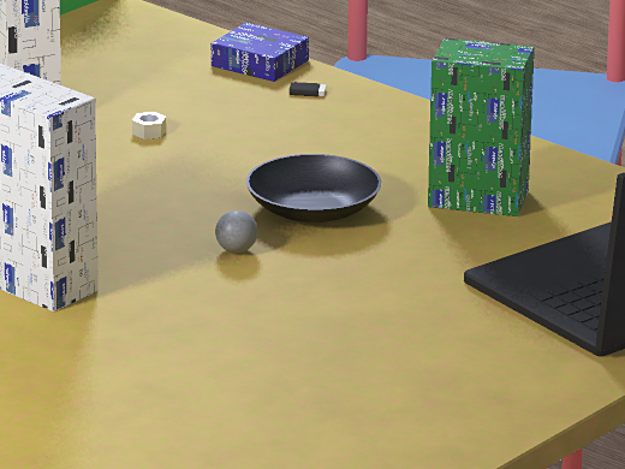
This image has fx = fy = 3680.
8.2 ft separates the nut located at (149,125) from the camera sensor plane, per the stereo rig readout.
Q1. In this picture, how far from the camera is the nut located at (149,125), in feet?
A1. 8.2 ft.

